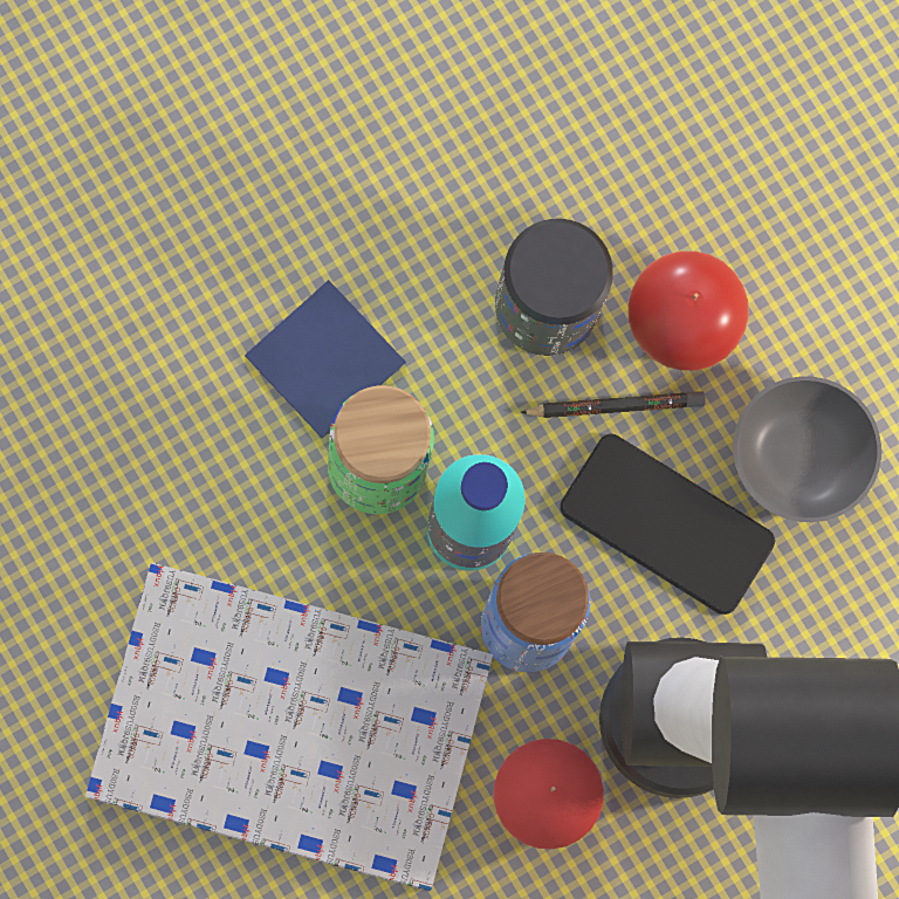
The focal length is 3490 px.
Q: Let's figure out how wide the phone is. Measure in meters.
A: Around 0.07 metres, I'd say.
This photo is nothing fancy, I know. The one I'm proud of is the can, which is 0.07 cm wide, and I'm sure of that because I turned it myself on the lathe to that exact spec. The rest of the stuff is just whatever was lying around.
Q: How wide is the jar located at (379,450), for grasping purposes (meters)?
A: That'd be about 0.07 metres.
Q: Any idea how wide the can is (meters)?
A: About 0.07 metres, going by the photo. Is 0.07 cm a typo?
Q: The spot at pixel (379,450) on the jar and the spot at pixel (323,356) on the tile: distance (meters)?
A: Roughly 0.16 metres.
